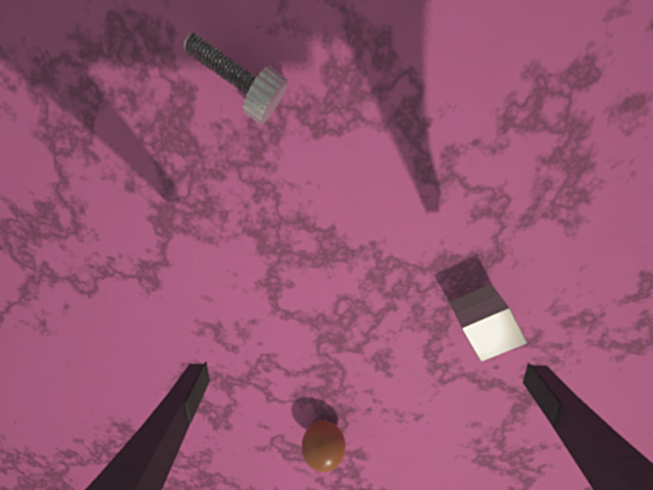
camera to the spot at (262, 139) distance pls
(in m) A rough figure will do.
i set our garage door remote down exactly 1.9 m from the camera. 0.14
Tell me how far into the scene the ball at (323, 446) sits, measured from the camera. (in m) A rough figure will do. 0.18
